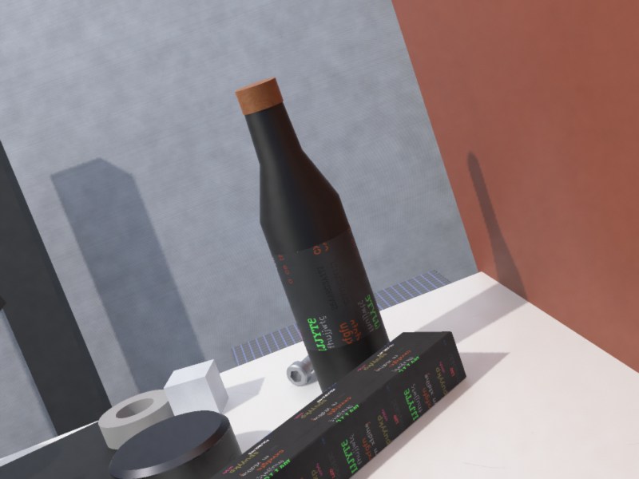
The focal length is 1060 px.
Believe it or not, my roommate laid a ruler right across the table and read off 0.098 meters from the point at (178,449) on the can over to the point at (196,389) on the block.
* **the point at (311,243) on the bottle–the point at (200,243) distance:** 1.756 meters
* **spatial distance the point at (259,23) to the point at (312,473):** 1.858 meters
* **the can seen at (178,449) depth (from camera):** 0.512 meters
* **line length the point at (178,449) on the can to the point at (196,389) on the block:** 0.098 meters
